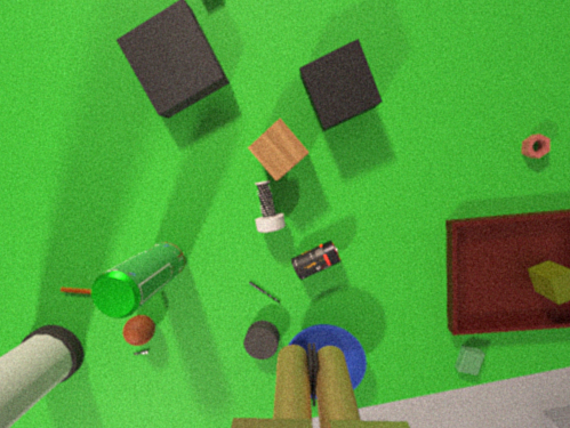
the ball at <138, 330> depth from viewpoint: 45 centimeters
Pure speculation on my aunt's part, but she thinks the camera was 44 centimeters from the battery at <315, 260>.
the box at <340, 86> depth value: 37 centimeters
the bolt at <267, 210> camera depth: 42 centimeters
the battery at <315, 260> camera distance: 42 centimeters
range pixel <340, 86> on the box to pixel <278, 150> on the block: 10 centimeters
